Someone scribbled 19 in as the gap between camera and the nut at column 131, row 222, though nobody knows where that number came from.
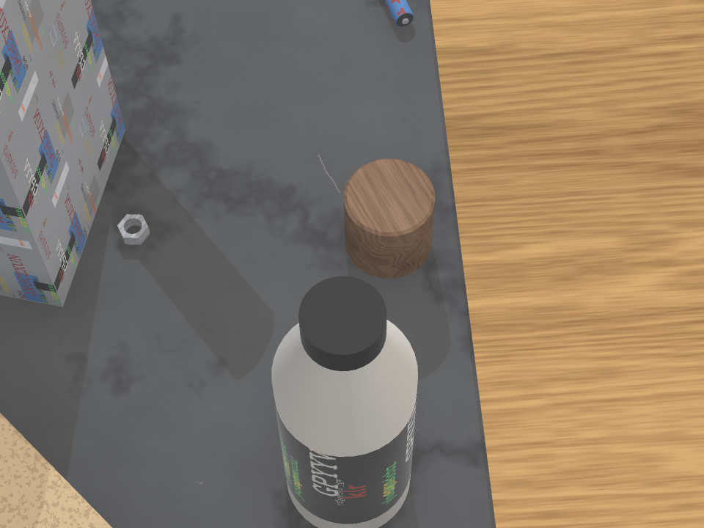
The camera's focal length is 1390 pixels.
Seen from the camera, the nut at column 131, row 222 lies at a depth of 26.2 in.
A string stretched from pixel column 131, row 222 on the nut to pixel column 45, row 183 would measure 3.1 in.
